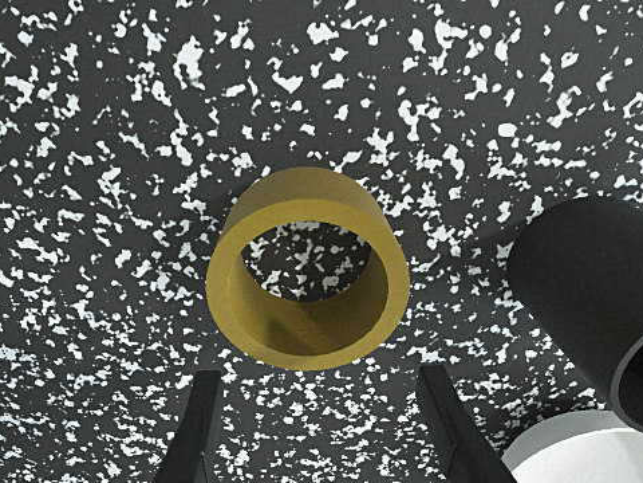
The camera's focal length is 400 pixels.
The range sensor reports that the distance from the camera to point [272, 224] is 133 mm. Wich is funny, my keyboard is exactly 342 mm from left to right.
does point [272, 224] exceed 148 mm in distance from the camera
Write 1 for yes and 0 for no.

0

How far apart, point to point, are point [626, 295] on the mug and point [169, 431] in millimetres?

230 mm

